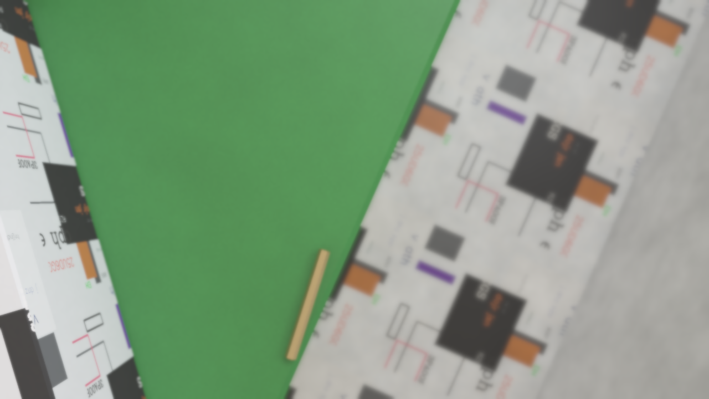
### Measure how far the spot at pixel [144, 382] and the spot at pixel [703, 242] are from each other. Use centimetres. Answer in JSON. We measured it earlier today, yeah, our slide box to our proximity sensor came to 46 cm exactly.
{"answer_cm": 61.8}

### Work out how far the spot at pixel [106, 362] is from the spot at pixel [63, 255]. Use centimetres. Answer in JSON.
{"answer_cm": 3.3}

